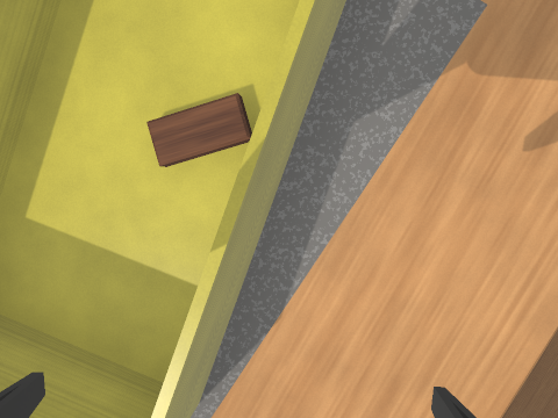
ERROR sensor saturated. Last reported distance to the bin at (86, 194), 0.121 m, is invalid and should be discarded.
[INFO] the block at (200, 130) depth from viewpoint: 0.223 m
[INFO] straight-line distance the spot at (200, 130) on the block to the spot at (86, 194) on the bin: 0.077 m
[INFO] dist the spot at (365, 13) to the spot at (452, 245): 0.127 m
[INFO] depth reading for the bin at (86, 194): 0.245 m
